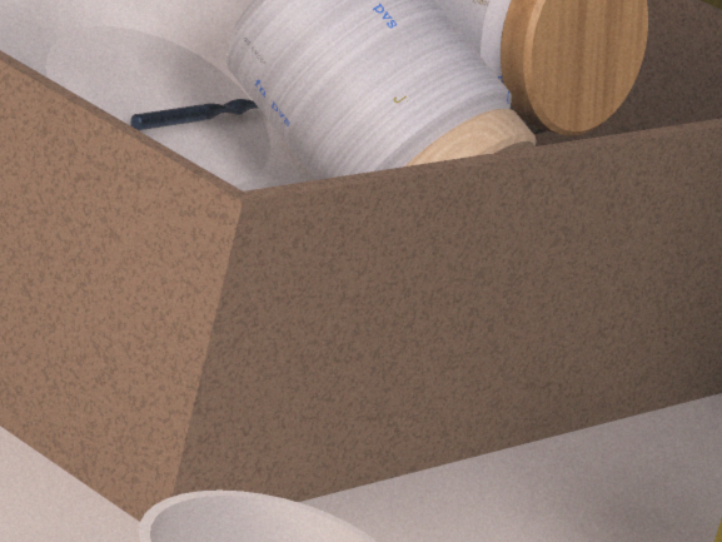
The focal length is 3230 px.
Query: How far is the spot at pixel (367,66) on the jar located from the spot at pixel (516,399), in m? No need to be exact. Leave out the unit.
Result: 0.14
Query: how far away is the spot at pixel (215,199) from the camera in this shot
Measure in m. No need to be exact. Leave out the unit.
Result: 1.02
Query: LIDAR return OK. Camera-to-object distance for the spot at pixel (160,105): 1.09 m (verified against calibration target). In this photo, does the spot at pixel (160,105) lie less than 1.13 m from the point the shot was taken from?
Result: Yes.
